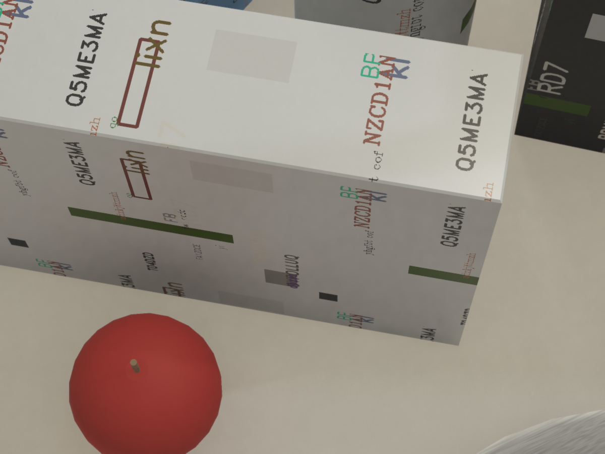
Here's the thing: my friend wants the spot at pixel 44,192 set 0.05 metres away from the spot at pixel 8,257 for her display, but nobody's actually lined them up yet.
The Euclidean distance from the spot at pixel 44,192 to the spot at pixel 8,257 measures 0.09 metres.
